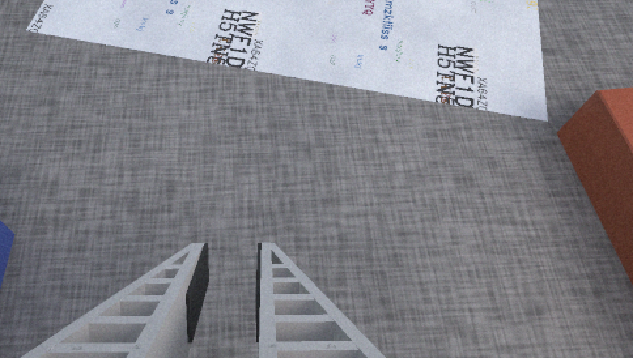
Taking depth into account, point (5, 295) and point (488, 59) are 11 inches apart.
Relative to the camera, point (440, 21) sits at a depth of 12.1 inches.
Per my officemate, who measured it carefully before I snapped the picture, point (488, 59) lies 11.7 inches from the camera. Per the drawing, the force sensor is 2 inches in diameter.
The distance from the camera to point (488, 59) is 11.7 inches.
